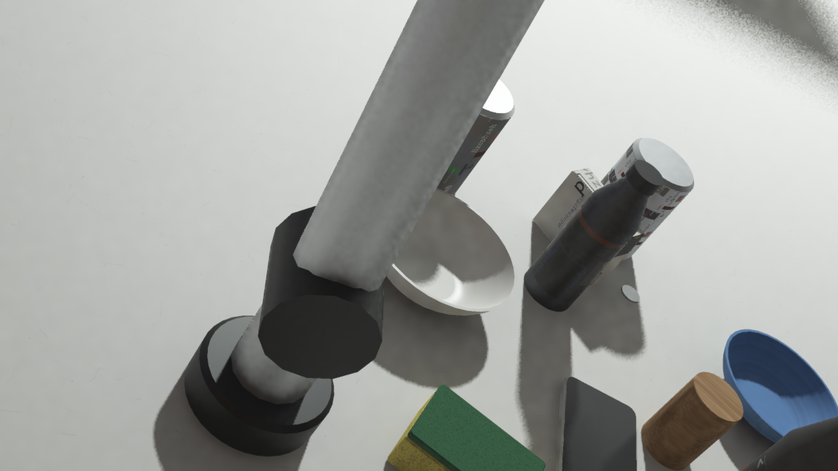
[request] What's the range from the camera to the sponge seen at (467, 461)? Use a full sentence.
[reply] The distance from the camera to the sponge seen at (467, 461) is 78.3 centimeters.
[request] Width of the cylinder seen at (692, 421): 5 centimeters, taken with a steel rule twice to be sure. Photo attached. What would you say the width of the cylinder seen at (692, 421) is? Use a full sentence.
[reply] The width across the cylinder seen at (692, 421) works out to 5 centimeters.
